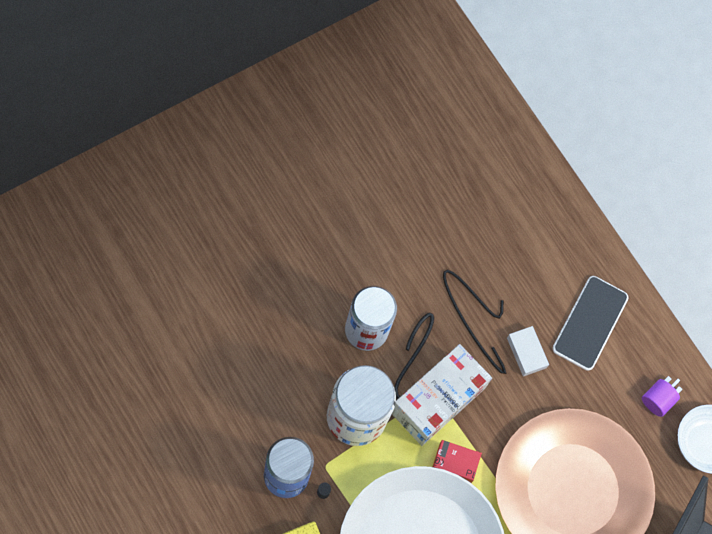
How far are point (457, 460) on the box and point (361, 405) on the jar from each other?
approx. 0.2 metres
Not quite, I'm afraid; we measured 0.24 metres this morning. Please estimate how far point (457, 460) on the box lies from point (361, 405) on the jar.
0.24 metres
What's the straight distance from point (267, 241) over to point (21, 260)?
approx. 0.44 metres
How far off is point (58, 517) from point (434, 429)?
approx. 0.66 metres
